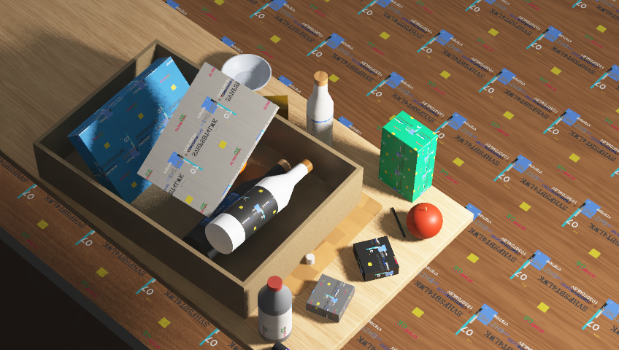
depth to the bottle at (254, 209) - 3.1 m.
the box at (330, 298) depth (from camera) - 3.1 m.
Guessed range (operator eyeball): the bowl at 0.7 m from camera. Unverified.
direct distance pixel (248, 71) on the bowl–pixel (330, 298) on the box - 0.7 m.
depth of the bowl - 3.5 m.
